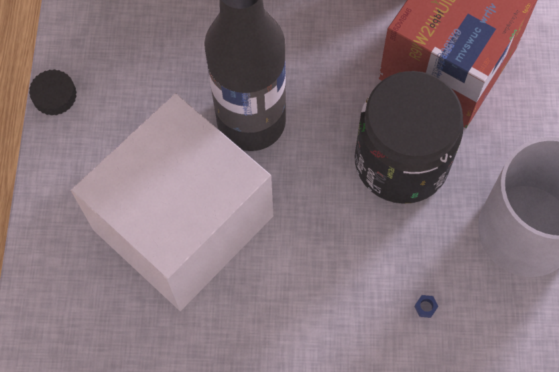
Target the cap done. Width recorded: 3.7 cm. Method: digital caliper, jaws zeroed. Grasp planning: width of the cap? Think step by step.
Physical span ~ 3.7 cm (your figure)
So the width is 3.7 cm.
